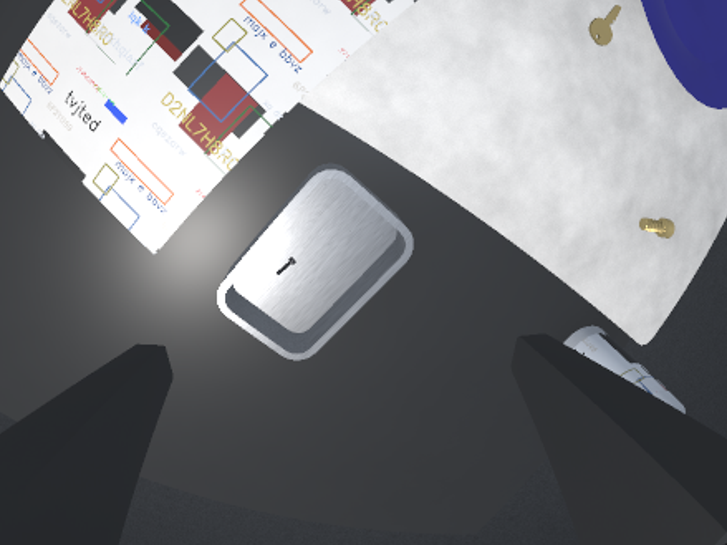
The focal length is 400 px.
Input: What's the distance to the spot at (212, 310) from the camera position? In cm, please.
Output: approximately 29.9cm
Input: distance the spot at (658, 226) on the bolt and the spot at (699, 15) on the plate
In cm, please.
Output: approximately 22.4cm
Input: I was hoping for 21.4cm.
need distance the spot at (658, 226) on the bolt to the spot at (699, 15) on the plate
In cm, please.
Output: approximately 22.4cm
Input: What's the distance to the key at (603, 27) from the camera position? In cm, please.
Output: approximately 23.9cm
